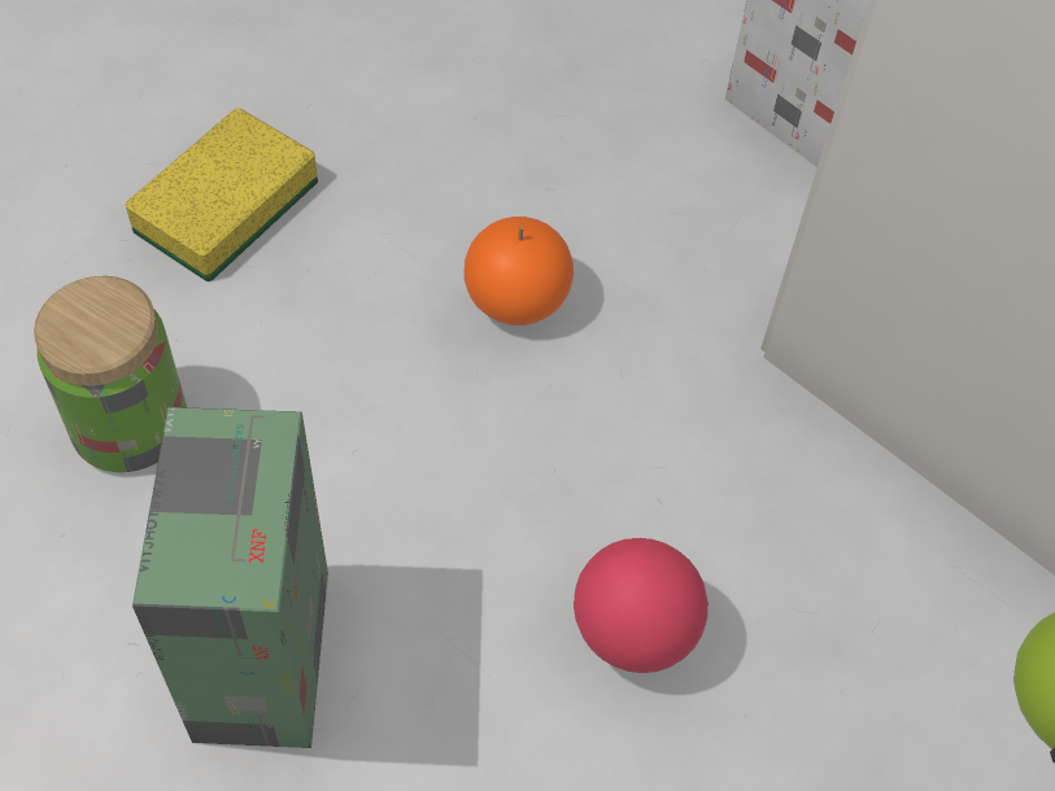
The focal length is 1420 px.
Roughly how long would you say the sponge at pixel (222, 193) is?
Approximately 110 millimeters.
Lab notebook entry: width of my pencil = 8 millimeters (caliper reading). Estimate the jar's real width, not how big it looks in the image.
Probably around 65 millimeters.
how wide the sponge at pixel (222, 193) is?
My estimate is 73 millimeters.
